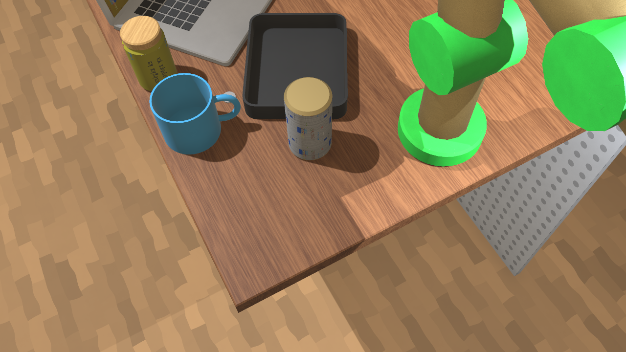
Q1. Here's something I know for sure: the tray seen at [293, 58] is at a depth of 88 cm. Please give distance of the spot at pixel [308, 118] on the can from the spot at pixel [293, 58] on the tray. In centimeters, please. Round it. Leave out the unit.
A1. 21

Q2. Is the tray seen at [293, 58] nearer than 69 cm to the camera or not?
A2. No

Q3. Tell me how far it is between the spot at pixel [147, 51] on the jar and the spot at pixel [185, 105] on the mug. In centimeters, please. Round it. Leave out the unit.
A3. 9

